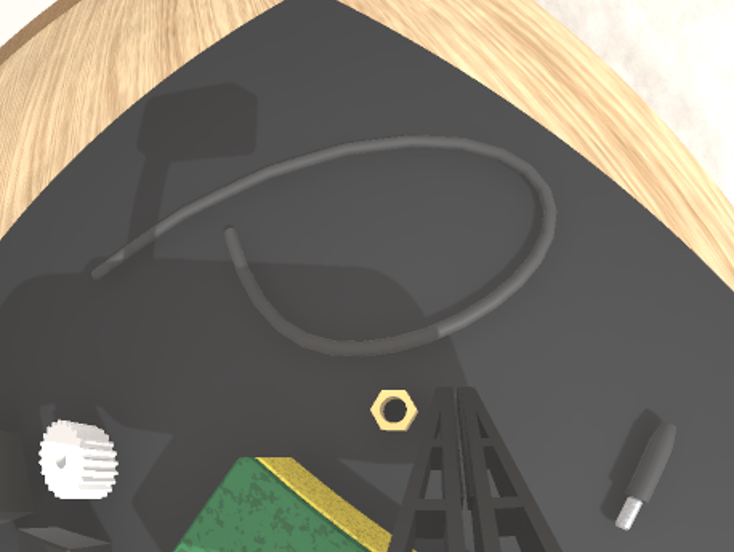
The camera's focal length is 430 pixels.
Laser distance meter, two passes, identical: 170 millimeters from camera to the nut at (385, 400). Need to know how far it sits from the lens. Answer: The distance between the lens and the nut at (385, 400) is 170 millimeters.
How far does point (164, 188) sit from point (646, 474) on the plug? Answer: The direct distance between point (646, 474) on the plug and point (164, 188) works out to 296 millimeters.
